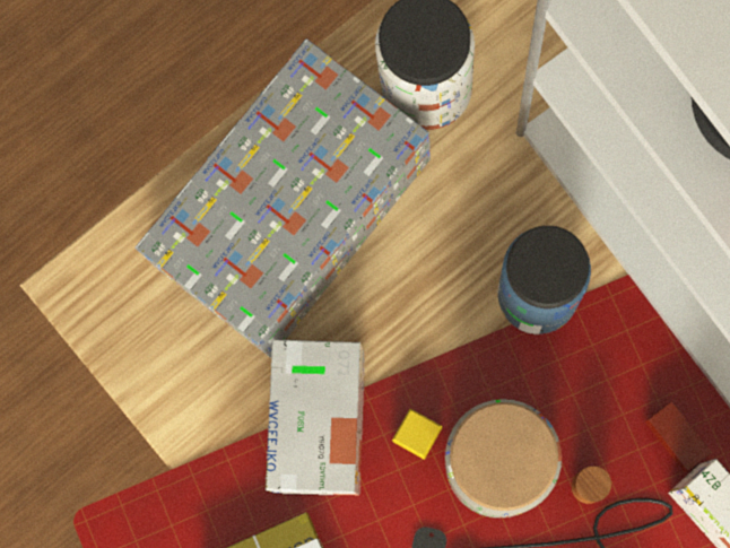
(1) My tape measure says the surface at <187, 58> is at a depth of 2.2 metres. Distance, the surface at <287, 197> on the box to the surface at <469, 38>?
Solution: 0.179 metres
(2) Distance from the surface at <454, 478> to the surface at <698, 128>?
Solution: 0.332 metres
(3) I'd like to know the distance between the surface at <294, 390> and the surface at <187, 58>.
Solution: 1 metre
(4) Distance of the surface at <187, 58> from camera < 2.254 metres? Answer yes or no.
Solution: yes
